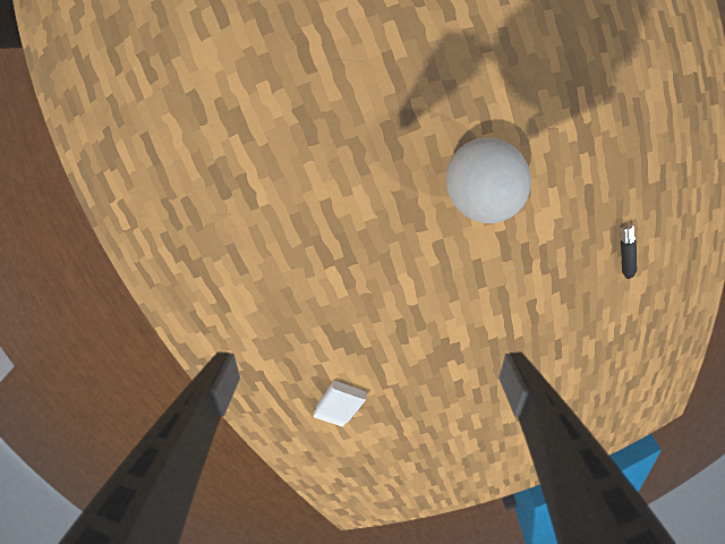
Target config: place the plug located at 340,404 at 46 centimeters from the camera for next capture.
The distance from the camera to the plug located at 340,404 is 33 centimeters.
